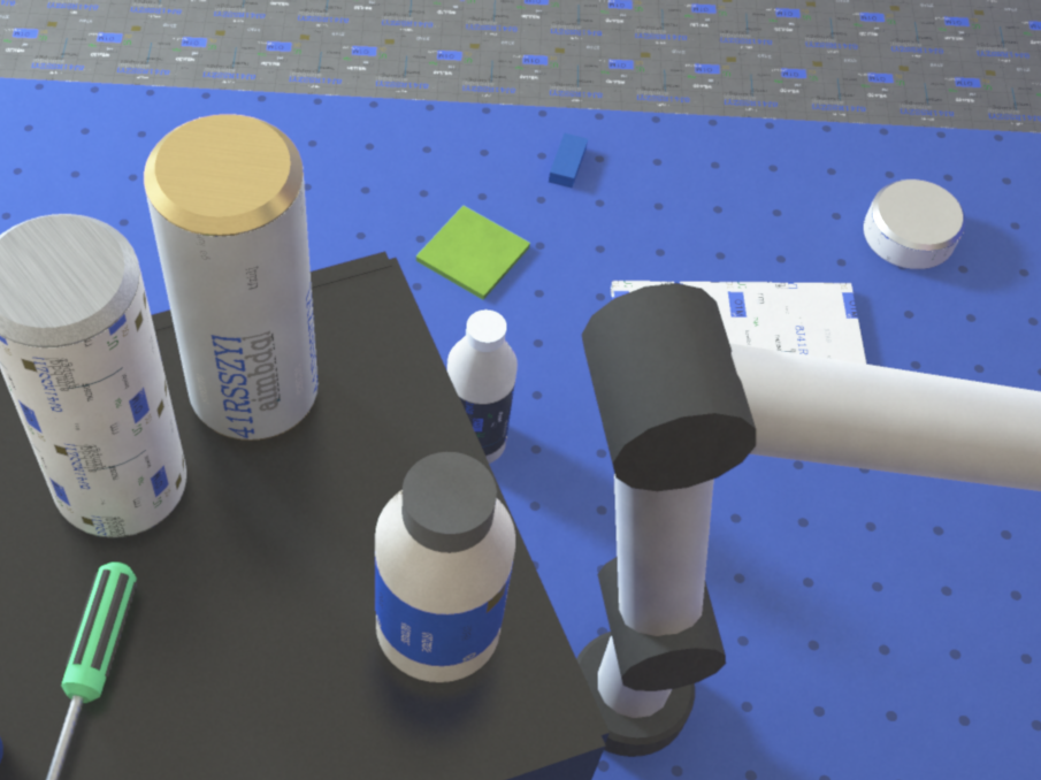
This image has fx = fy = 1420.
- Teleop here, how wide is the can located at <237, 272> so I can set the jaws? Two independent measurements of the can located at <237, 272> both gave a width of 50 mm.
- 50 mm.
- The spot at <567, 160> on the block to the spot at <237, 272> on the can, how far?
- About 939 mm.
